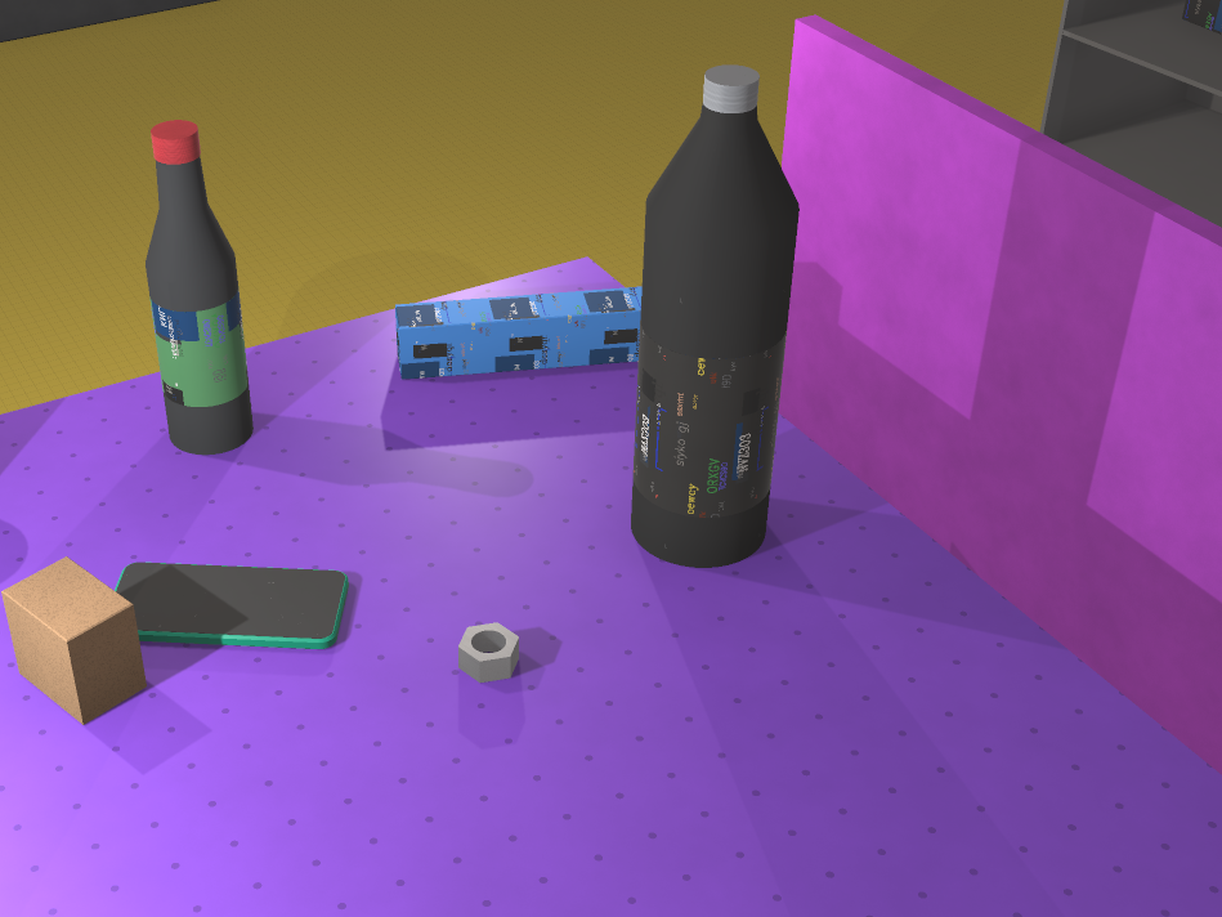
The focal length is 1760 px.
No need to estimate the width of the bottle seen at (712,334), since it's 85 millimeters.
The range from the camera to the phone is 1091 millimeters.
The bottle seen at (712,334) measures 85 millimeters across.
